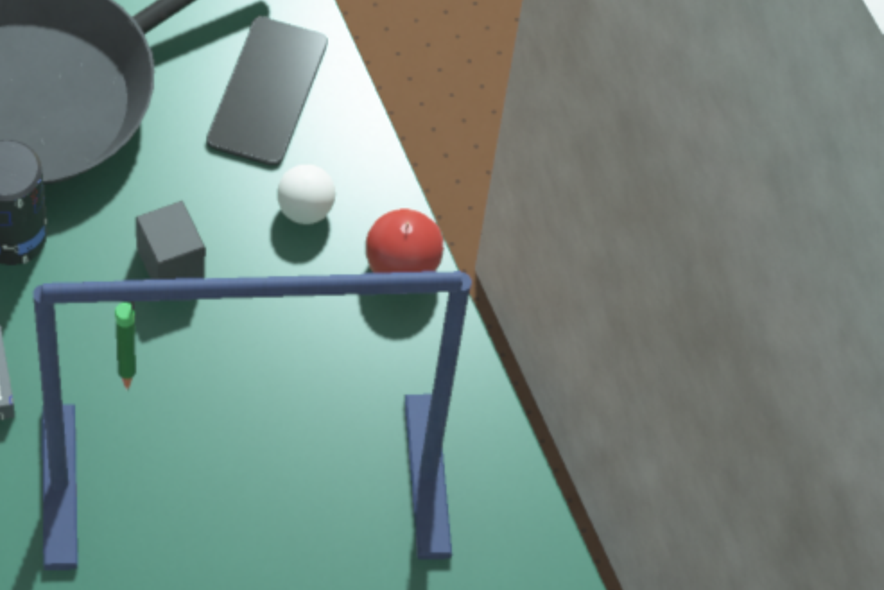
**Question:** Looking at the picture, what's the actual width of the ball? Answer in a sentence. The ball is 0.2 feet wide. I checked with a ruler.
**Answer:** The physical width of the ball comes out to 0.2 feet.

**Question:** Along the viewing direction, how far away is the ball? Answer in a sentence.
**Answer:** Measured from the camera, the ball is 9.8 feet away.

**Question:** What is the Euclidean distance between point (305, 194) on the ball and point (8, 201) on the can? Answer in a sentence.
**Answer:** The direct distance between point (305, 194) on the ball and point (8, 201) on the can works out to 1.1 feet.

